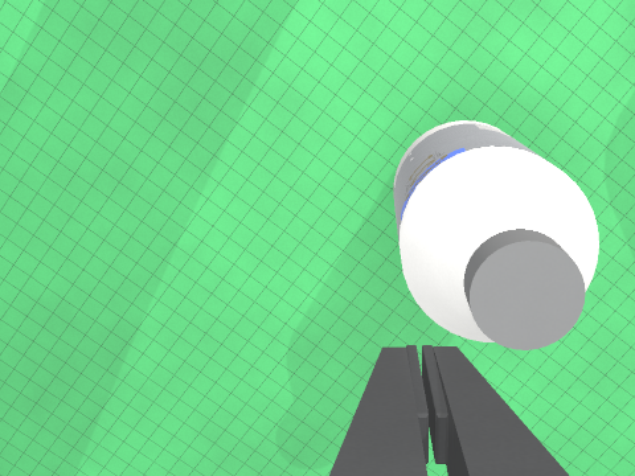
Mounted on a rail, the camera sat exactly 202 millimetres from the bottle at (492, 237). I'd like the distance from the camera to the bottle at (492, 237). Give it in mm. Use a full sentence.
Along the camera's viewing axis, the bottle at (492, 237) is 202 millimetres out.
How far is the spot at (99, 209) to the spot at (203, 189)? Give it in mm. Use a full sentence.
The vector from the spot at (99, 209) to the spot at (203, 189) has a length of 49 millimetres.
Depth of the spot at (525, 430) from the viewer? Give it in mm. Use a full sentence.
In camera coordinates, the spot at (525, 430) has a depth of 108 millimetres.
